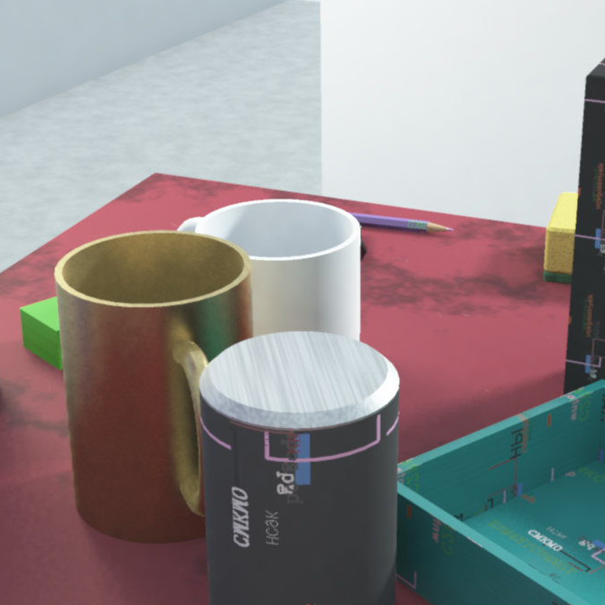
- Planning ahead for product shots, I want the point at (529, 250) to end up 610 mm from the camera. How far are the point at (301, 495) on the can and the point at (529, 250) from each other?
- about 446 mm
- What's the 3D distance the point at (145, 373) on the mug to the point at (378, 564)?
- about 126 mm
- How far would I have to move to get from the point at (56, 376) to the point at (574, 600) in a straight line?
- about 349 mm
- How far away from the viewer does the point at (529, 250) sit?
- about 934 mm
